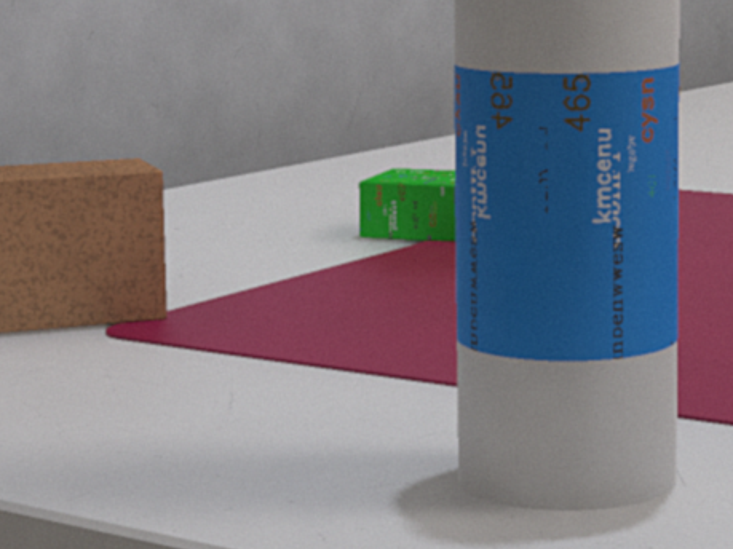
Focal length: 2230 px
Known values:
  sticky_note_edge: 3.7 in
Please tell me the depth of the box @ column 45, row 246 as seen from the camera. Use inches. About 31.9 in.
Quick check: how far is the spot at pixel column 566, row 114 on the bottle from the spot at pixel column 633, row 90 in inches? About 0.7 in, straight-line.
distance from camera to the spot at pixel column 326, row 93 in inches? 54.7 in or so.
